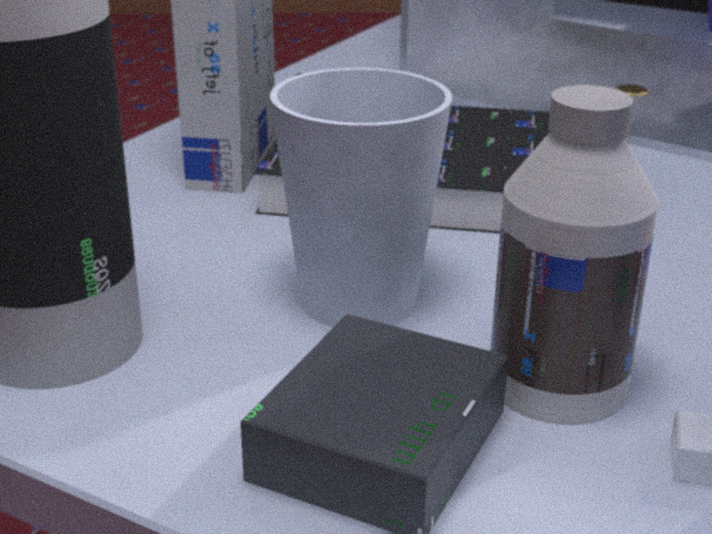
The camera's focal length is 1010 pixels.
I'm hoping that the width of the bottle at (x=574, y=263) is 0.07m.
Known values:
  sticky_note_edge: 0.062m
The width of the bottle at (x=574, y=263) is 0.057m.
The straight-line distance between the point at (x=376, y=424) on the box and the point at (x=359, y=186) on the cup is 0.114m.
